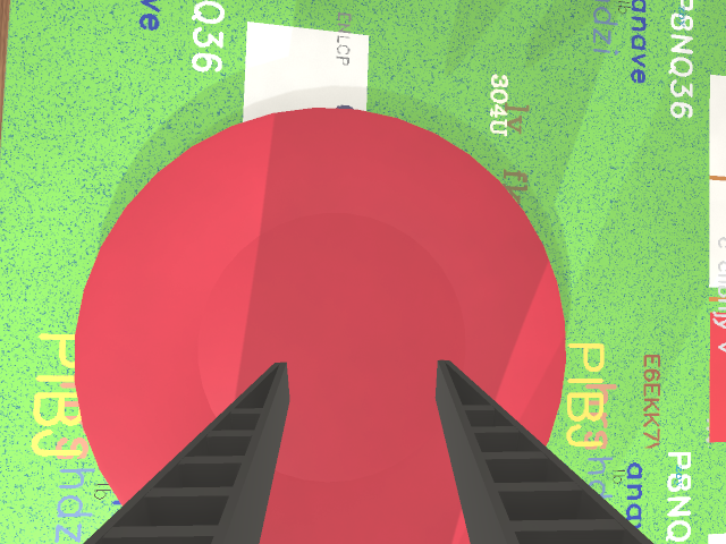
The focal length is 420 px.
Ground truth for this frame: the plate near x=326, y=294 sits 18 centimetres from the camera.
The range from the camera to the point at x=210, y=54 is 18 centimetres.
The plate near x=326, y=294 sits 18 centimetres from the camera.
